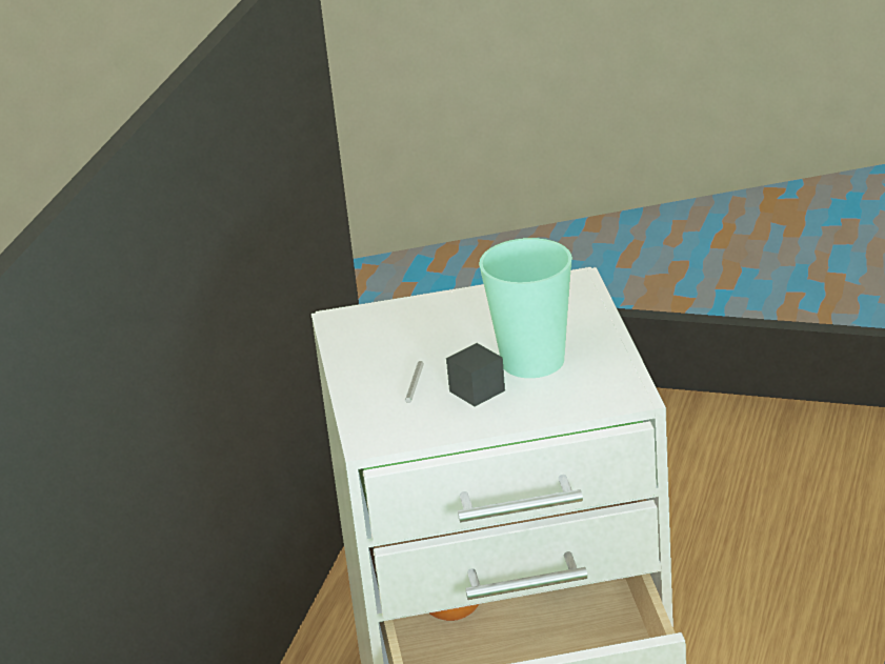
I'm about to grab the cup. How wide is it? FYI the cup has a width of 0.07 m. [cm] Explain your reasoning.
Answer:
Physical size = 7.0 cm, as given
So the width is 7.0 cm.
